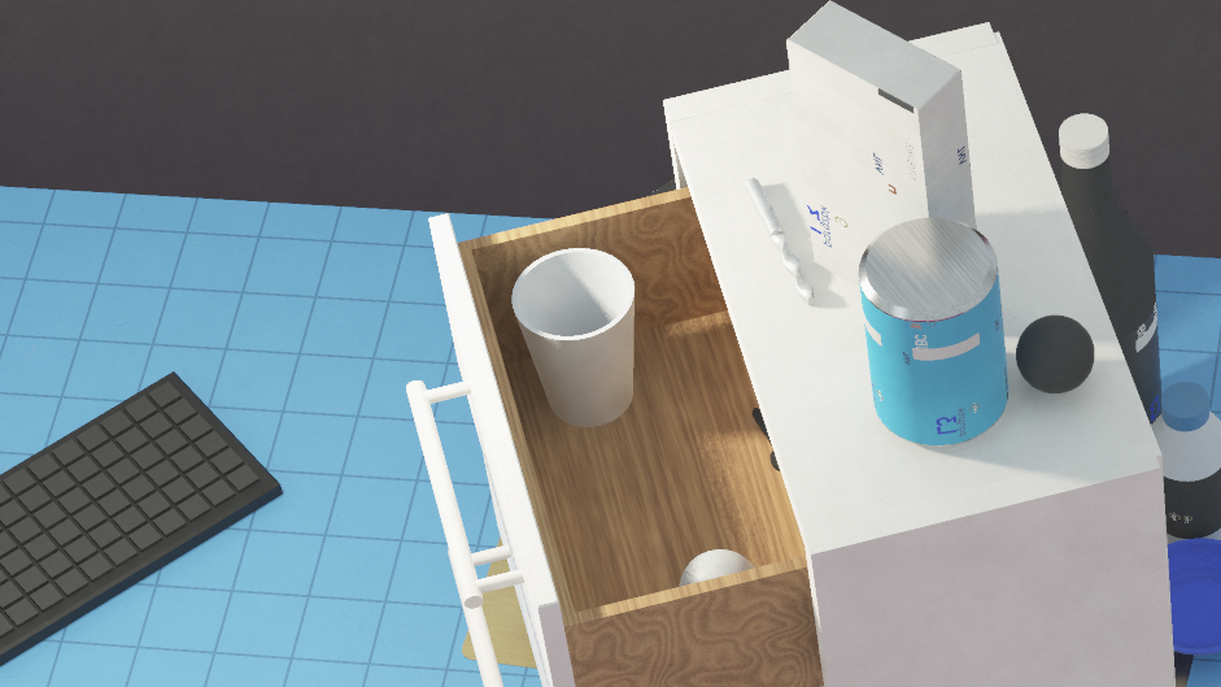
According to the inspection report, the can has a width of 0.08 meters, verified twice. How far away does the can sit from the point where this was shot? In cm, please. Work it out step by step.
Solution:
True span = 8.0 cm (given)
Edge pixels: (866, 340), (1002, 323)
Apparent span = √((1002 - 866)² + (340 - 323)²) = 137 px
Focal length ≈ 5580 px
Depth = focal length × true span / apparent span = 5580 × 8.0 / 137 = 325.8 cm
